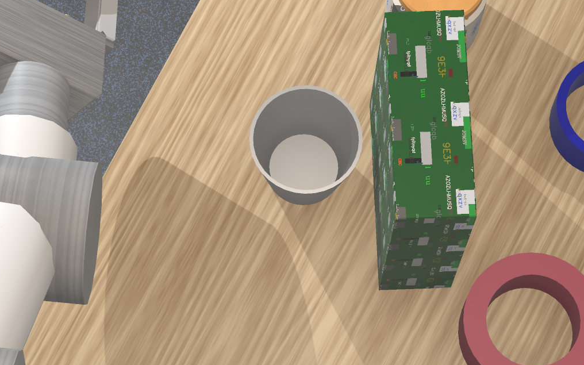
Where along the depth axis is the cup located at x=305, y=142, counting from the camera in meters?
about 1.94 m
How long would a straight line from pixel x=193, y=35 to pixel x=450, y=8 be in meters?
about 0.24 m
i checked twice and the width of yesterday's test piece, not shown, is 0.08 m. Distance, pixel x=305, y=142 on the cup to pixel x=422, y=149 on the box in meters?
about 0.25 m
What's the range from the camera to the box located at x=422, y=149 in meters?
about 1.71 m
